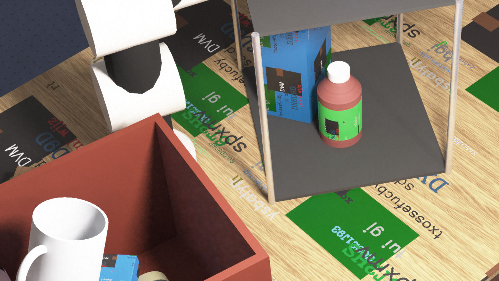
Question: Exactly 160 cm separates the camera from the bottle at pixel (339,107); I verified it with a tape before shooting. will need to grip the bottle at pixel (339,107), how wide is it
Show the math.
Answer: Distance from the camera ≈ 160.0 cm (your figure)
Edge pixels: (318, 104), (361, 104)
Size in the image = 361 - 318 = 43 px
Focal length ≈ 1160 px
True size = distance from the camera * size in the image / focal length = 160.0 * 43 / 1160 = 5.9 cm
